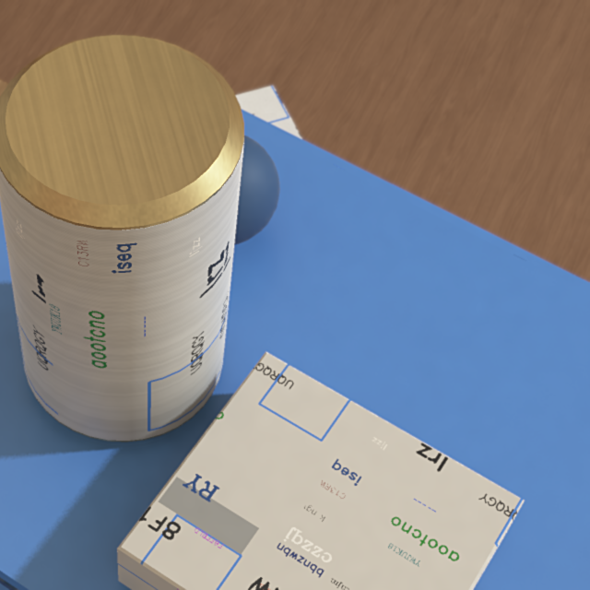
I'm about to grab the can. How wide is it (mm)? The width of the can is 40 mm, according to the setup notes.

40

